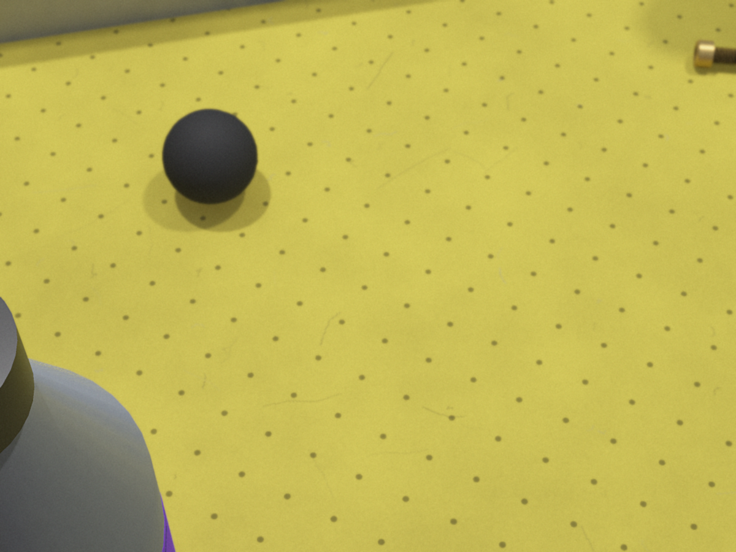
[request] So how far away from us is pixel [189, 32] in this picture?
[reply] Approximately 18.2 inches
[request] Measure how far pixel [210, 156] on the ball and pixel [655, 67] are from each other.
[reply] Approximately 6.2 inches
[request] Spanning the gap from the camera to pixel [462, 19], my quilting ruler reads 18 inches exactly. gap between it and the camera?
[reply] 18 inches
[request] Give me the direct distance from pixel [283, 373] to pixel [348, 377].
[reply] Approximately 0.7 inches
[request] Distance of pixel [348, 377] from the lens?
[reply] Approximately 14.6 inches
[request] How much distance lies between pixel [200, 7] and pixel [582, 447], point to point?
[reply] Approximately 8 inches
